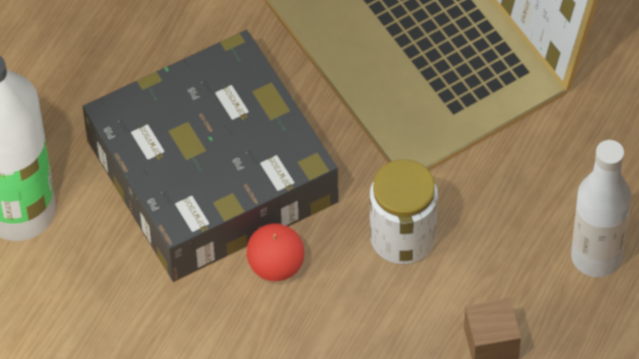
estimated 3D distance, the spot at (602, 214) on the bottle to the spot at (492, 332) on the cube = 0.2m
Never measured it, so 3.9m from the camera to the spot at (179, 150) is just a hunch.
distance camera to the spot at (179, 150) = 3.7m
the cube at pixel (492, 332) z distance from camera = 3.6m
